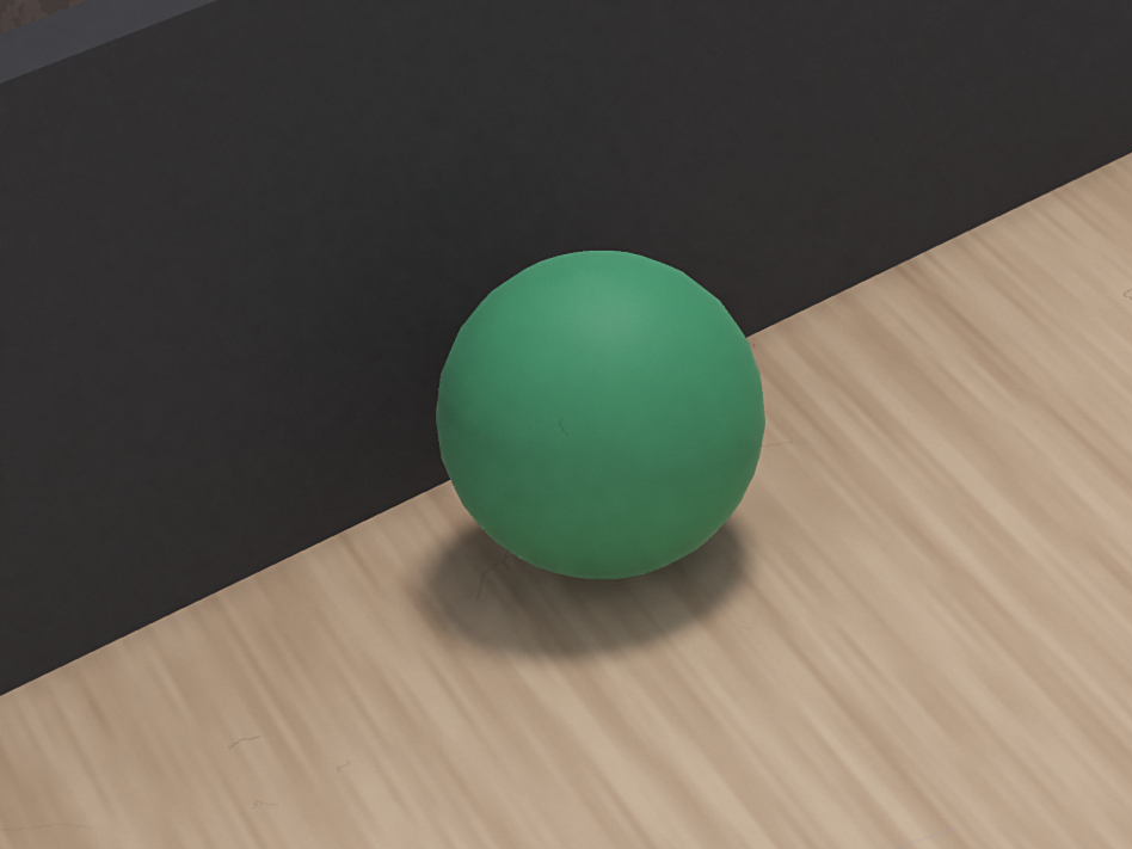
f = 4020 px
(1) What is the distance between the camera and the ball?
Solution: The depth is 0.47m.
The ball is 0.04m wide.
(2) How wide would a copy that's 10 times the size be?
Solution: That would be 0.4m.
